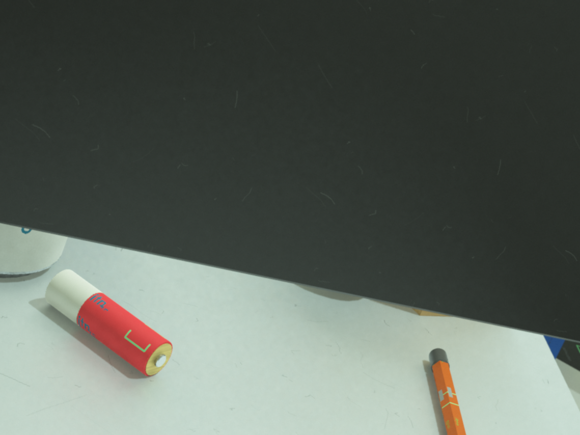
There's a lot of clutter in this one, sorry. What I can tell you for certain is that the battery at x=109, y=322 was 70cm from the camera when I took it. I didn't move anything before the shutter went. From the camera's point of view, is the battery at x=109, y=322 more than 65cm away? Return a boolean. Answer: True
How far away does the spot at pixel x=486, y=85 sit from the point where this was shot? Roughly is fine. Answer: That's 57cm.
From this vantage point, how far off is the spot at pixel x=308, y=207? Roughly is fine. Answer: The camera is 57cm from the spot at pixel x=308, y=207.
